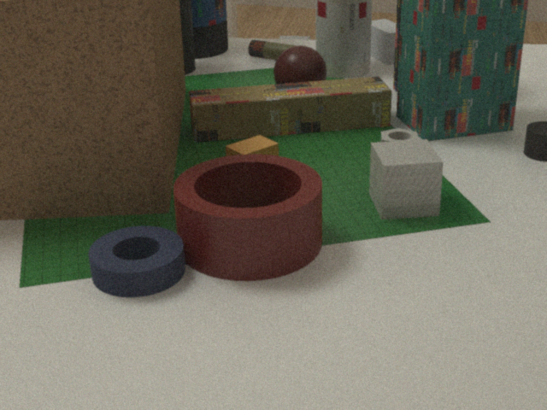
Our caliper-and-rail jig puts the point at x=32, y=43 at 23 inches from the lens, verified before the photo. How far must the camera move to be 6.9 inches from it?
16.1 inches

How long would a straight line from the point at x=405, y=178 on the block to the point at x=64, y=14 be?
around 10.9 inches

